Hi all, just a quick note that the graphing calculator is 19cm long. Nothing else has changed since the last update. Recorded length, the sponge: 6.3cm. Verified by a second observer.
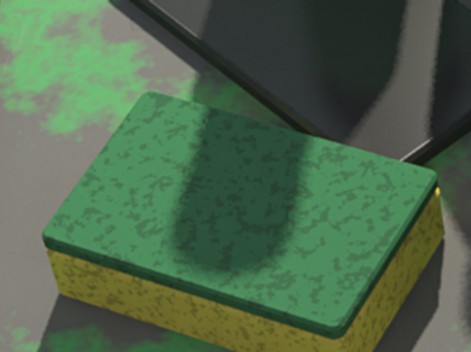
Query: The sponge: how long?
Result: 6.3cm.
